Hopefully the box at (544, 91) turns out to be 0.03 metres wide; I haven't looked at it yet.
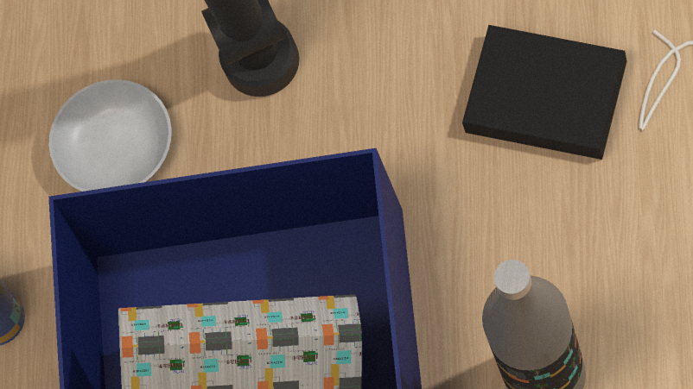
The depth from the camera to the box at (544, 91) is 2.75 metres.
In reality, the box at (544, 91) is 0.14 metres wide.
